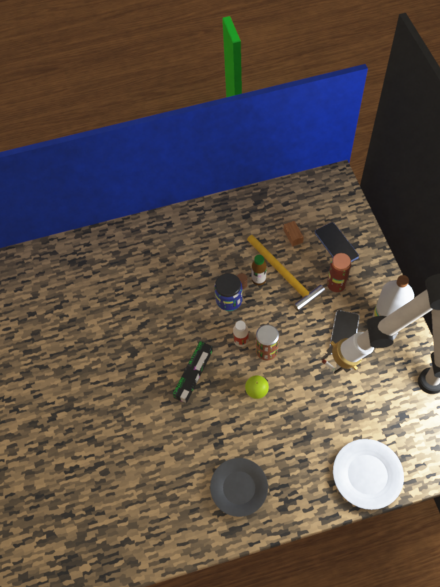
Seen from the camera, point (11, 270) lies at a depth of 220 cm.
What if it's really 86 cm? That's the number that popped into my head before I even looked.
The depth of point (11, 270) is 220 cm.
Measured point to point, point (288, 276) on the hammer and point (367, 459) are 61 cm apart.
